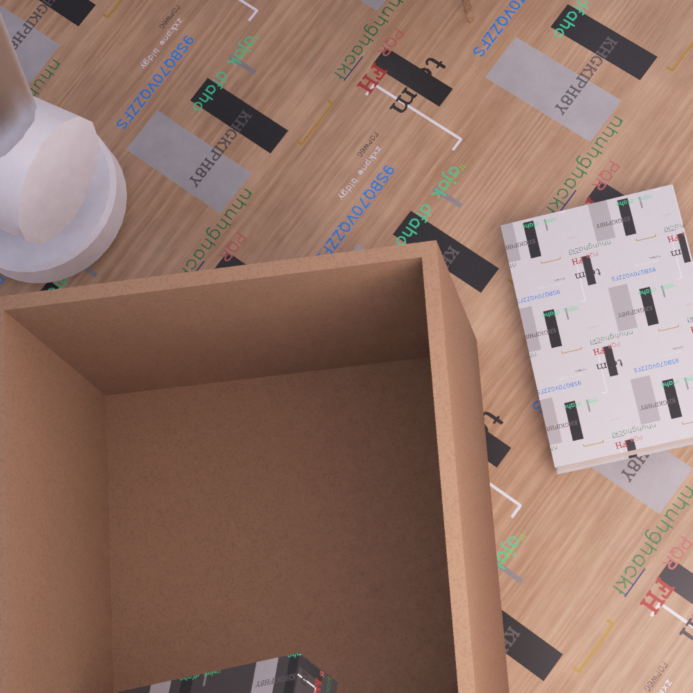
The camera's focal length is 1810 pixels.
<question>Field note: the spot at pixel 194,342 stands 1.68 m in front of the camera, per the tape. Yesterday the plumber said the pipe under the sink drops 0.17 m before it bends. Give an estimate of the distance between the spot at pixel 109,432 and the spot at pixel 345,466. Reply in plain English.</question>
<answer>Measured in 3D, the distance from the spot at pixel 109,432 to the spot at pixel 345,466 is 0.25 m.</answer>
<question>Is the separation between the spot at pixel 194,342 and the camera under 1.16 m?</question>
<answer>no</answer>
